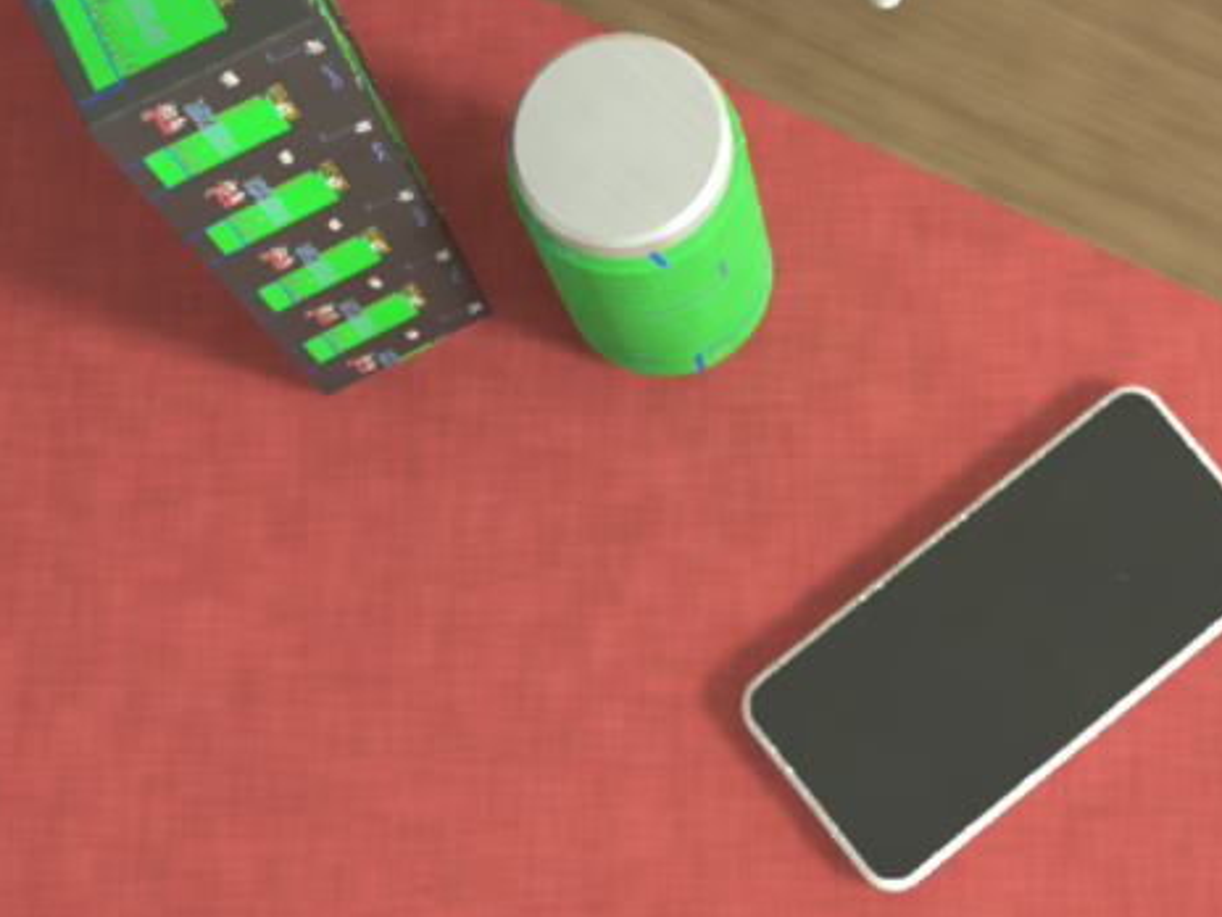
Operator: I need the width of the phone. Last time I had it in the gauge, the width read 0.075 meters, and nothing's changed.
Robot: 0.075 meters
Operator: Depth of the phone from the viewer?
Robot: The camera is 1.031 meters from the phone.
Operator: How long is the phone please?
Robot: 0.156 meters.
